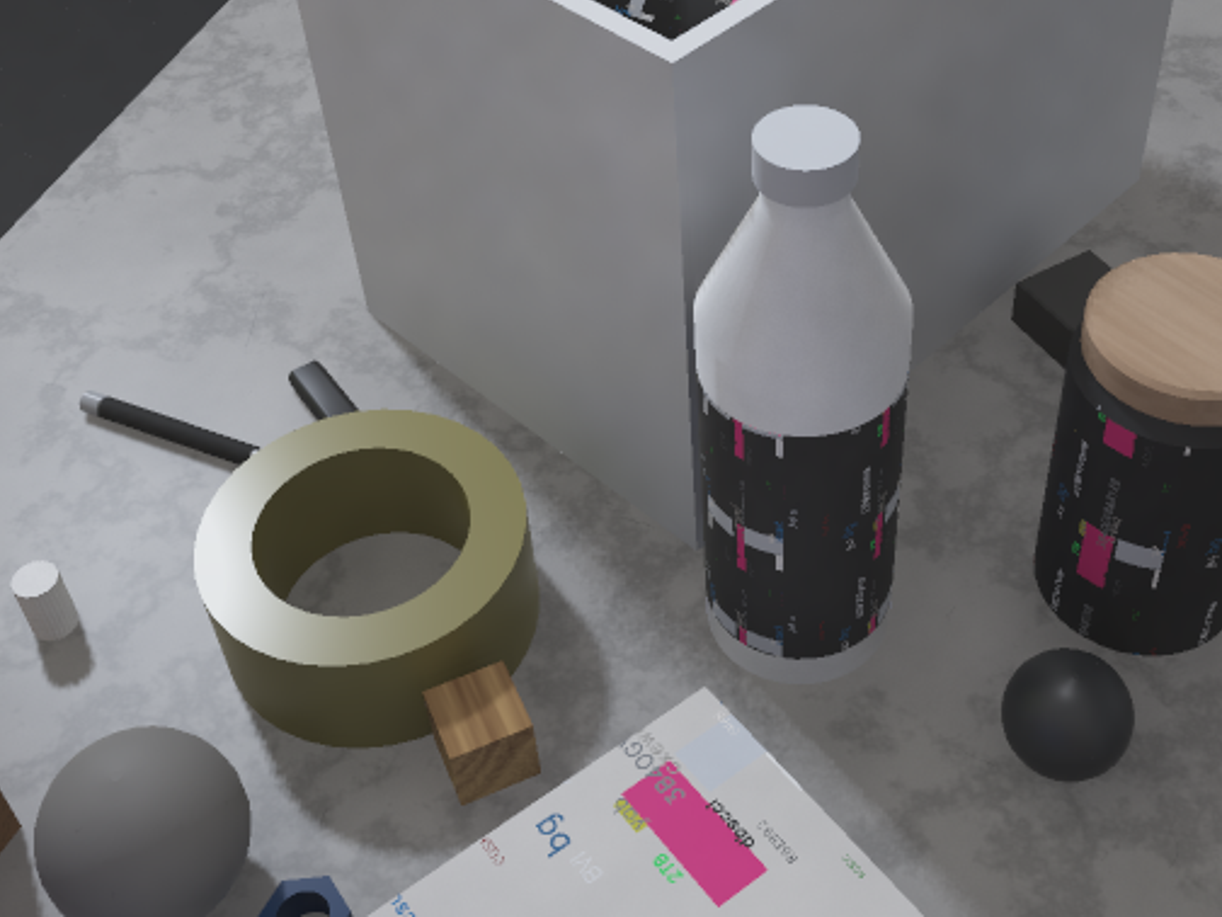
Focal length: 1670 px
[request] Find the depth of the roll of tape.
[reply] 62.3 centimeters.
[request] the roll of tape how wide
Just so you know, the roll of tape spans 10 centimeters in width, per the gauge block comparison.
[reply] 10 centimeters.
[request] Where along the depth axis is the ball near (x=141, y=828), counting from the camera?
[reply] 45 centimeters.
